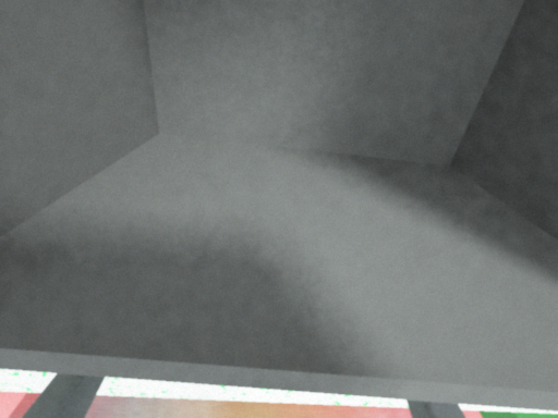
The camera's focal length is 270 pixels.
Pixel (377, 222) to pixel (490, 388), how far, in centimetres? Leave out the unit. 3.5
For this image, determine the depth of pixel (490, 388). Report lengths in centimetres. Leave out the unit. 3.2
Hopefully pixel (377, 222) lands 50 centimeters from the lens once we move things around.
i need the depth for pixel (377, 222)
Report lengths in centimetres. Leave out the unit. 6.2
